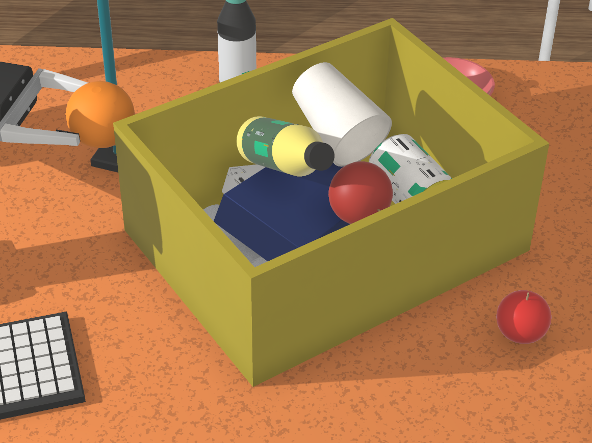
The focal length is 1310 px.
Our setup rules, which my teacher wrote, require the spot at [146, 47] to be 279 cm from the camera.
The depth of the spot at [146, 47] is 348 cm.
